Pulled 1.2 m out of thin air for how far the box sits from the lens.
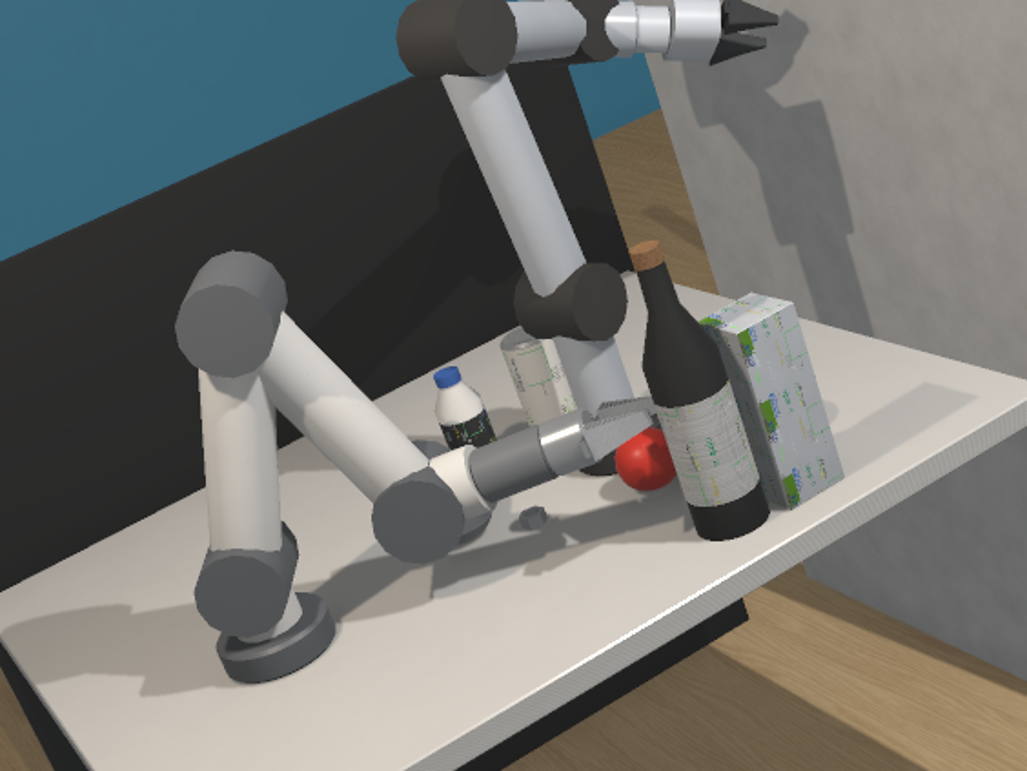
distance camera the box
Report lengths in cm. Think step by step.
True size ~ 20.8 cm
Endpoints: (740, 299), (815, 495)
Size in pixels = sqrt((815 - 740)**2 + (495 - 299)**2) = 210 px
Focal length ~ 1870 px
Depth = focal length * true size / size in pixels = 1870 * 20.8 / 210 = 185.2 cm
